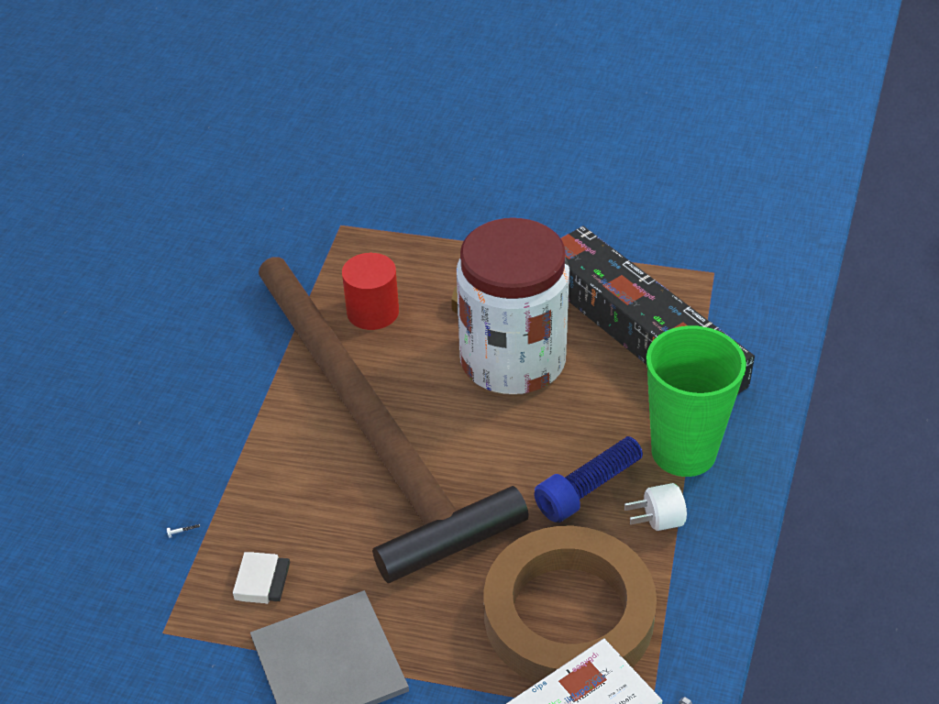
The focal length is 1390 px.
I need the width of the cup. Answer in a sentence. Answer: It measures about 60 mm.
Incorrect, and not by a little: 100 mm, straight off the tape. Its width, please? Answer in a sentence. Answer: I'll go with the given 100 mm.
